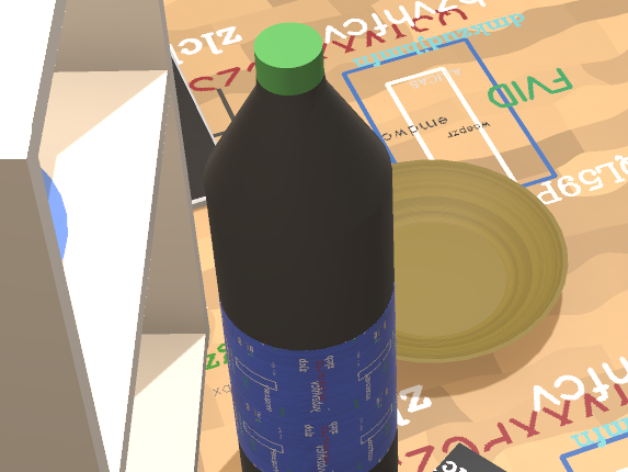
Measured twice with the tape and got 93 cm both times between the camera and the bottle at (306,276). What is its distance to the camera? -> 93 cm
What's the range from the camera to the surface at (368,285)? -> 96 cm
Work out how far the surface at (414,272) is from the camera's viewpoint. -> 124 cm
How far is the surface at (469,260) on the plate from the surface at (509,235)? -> 3 cm
